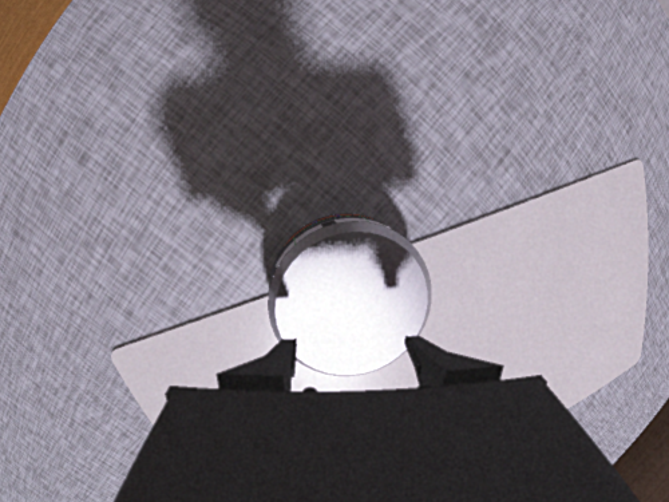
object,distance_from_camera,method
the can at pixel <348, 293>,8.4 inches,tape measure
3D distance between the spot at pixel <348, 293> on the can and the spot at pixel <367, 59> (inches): 6
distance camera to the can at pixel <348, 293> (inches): 8.4
